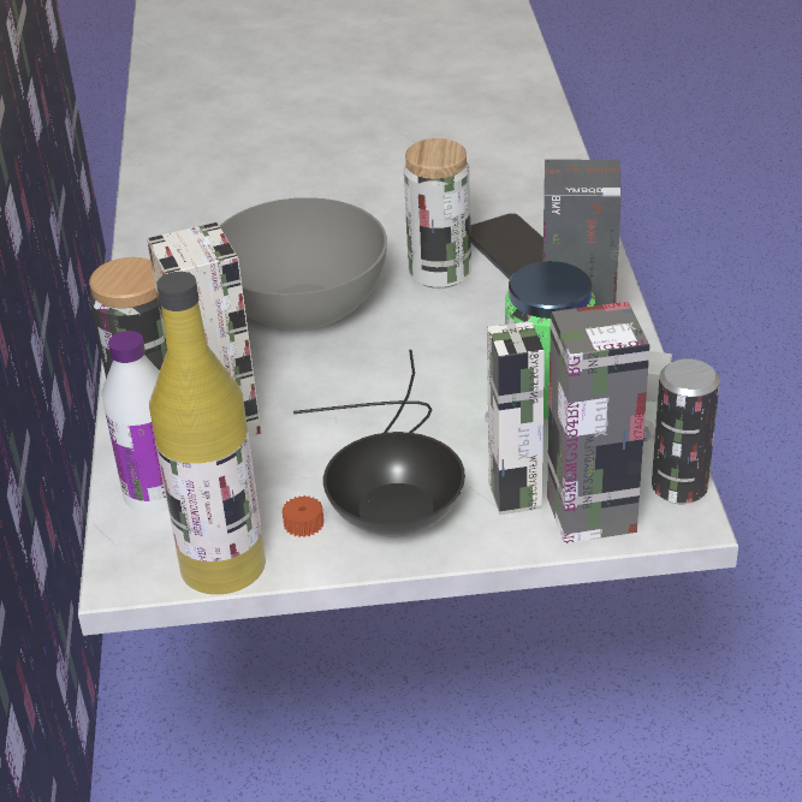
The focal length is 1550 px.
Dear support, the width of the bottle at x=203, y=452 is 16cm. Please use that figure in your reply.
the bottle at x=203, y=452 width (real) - 16cm
